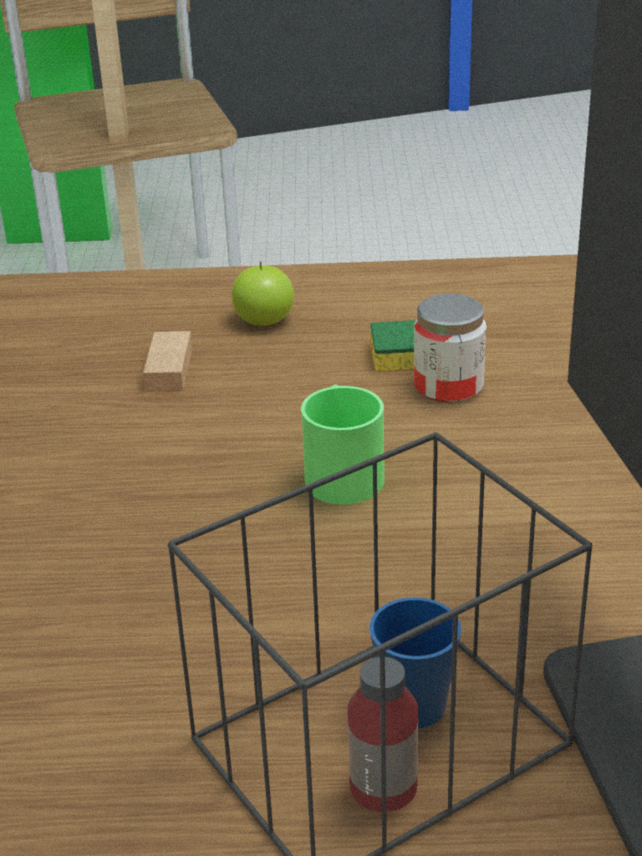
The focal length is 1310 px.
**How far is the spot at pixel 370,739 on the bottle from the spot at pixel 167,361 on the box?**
24.8 inches.

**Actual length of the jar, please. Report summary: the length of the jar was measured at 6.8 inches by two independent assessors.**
6.8 inches.

